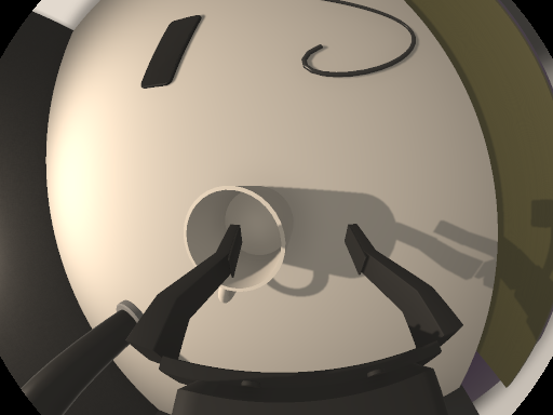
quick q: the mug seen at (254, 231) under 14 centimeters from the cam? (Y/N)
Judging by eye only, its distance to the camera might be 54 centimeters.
N
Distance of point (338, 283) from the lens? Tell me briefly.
The camera is 22 centimeters from point (338, 283).
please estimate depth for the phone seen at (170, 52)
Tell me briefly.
Close to 21 centimeters.
